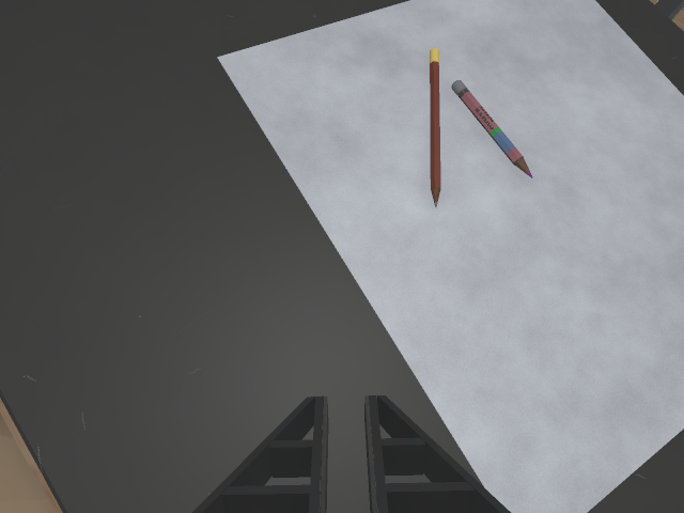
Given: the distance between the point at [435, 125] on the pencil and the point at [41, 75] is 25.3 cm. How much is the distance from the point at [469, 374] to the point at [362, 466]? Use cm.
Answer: 7.9 cm
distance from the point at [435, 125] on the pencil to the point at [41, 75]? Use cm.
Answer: It comes to 25.3 cm.
